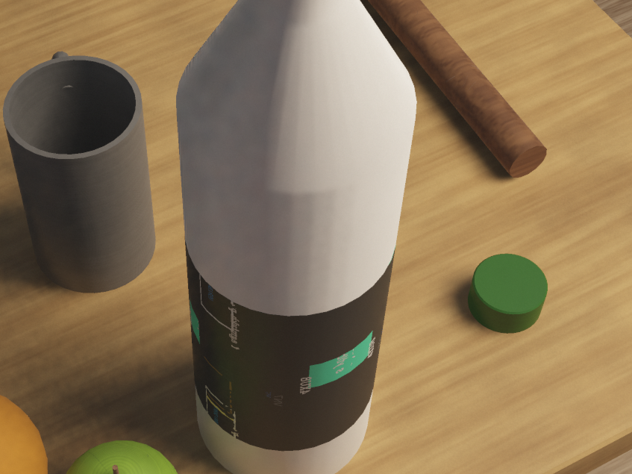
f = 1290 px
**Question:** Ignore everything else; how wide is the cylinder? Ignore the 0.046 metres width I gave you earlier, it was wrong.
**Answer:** 0.038 metres

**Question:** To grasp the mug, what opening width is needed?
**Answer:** 0.066 metres

